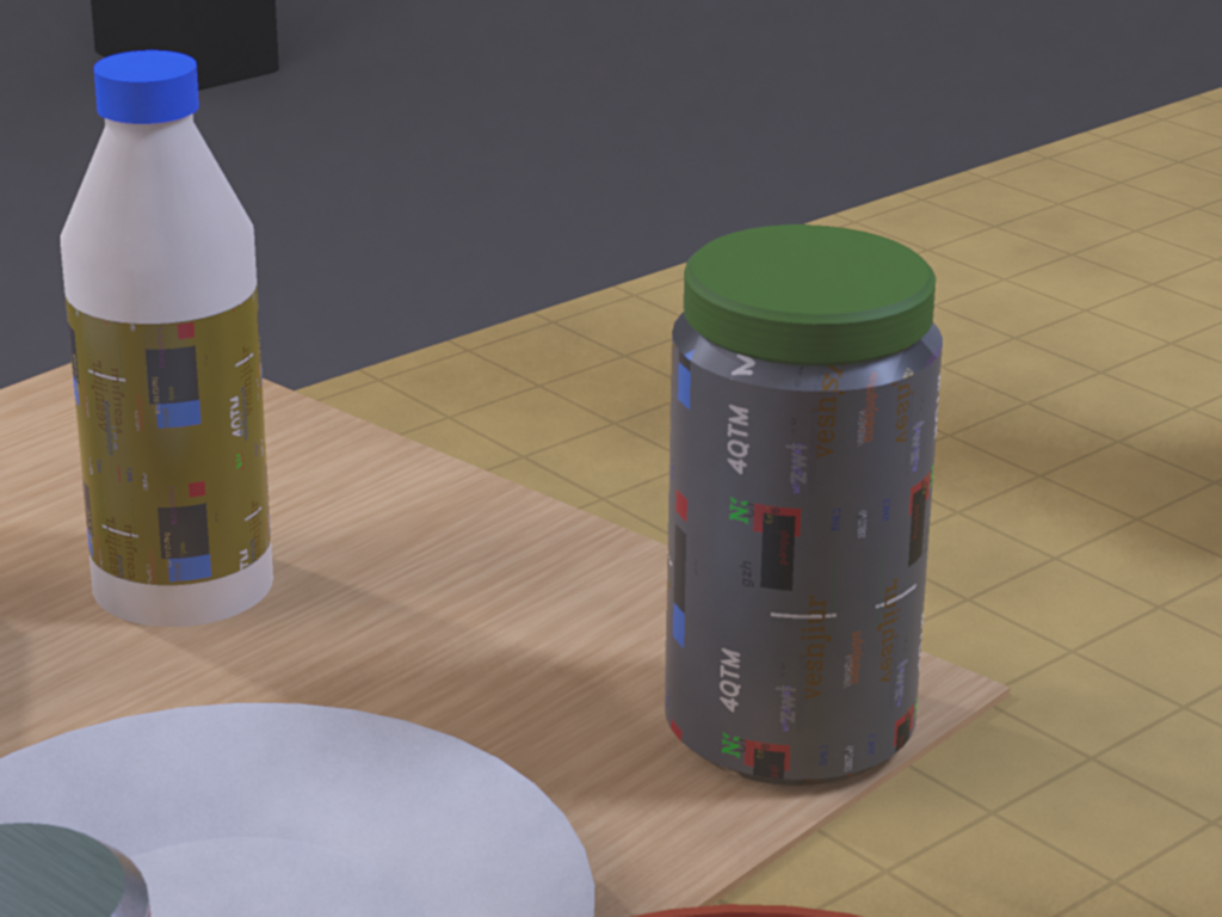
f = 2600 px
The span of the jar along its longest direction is 6 inches.
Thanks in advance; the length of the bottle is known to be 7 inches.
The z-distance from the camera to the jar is 27 inches.
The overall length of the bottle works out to 7 inches.
